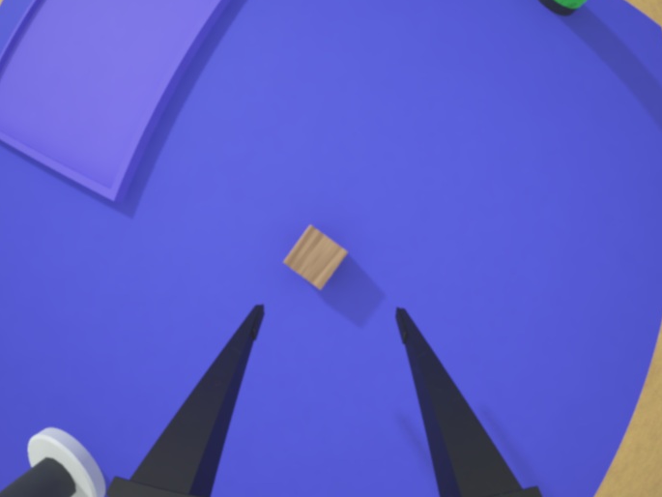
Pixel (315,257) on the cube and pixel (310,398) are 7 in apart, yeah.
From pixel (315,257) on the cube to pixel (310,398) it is 7 in.
